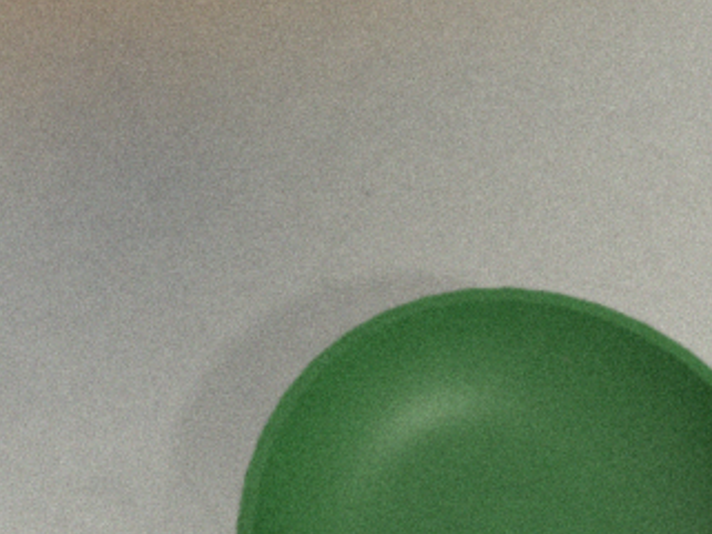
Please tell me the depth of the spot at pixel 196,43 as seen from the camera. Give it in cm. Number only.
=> 26.5
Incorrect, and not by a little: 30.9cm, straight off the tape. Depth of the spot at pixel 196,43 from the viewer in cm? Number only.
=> 30.9
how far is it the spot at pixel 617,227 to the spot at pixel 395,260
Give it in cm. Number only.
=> 6.4
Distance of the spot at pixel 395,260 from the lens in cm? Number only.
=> 27.2
